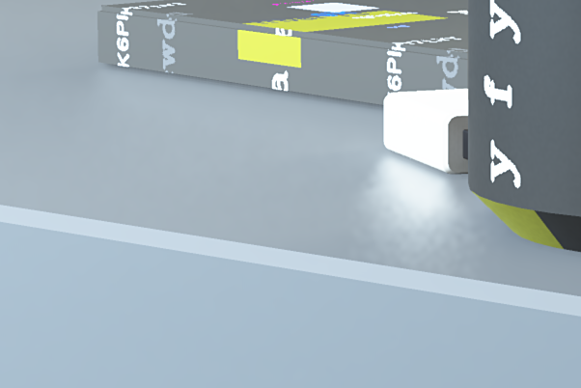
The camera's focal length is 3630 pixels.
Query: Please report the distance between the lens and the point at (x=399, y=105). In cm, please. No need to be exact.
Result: Approx. 57 cm
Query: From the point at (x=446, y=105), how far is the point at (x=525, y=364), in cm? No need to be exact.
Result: Approx. 11 cm
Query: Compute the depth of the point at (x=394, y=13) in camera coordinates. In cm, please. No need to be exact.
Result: Approx. 68 cm
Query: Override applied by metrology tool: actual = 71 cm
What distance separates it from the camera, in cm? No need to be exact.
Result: 71 cm
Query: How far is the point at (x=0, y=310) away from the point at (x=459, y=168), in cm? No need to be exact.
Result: Approx. 8 cm
